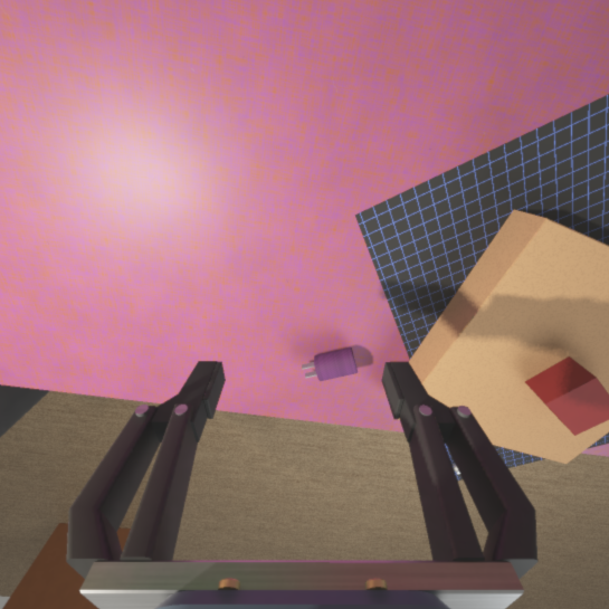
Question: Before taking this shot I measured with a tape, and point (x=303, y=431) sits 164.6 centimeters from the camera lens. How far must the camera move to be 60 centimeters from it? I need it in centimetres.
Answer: 104.6

